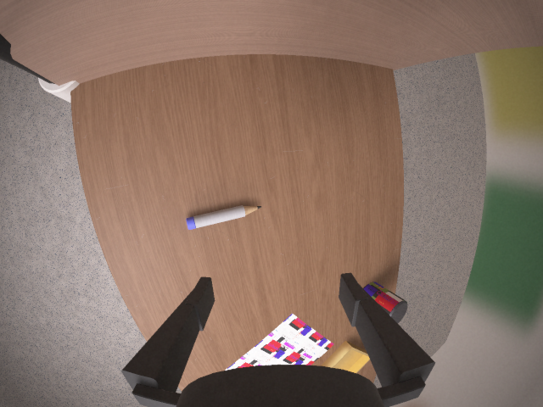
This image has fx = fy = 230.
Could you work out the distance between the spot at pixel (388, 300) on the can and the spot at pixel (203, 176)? 18 inches.
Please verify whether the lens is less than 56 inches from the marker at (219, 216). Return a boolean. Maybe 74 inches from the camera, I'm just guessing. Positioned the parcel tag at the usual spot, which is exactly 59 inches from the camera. True.
